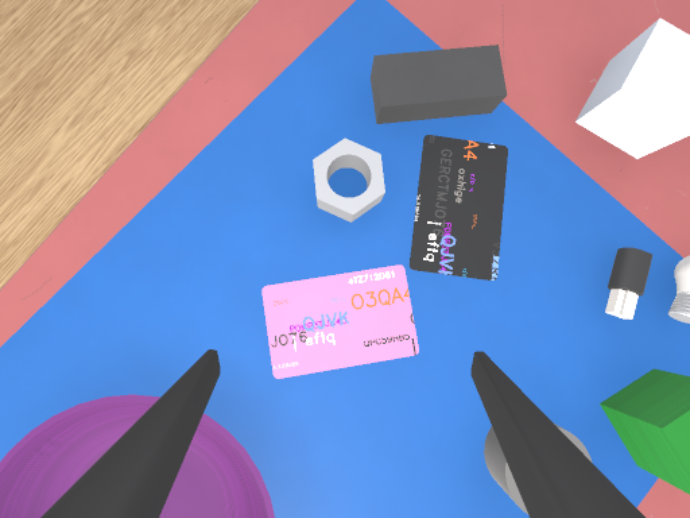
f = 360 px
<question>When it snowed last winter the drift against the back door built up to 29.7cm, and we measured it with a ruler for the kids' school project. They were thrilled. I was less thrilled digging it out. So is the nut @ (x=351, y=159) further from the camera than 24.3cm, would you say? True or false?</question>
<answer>false</answer>
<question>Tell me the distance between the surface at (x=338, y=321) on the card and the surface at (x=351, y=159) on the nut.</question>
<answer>It's about 9.5cm.</answer>
